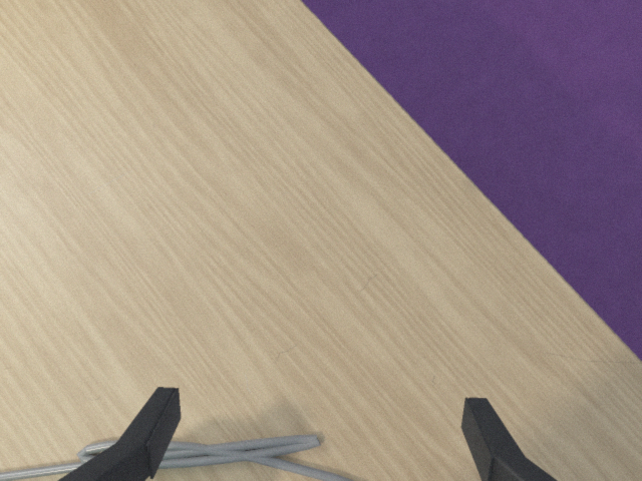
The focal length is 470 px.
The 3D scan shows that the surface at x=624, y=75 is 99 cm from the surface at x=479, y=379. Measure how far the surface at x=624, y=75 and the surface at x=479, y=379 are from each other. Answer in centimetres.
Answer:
99 centimeters
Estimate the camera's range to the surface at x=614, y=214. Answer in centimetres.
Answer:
approximately 92.9 centimeters
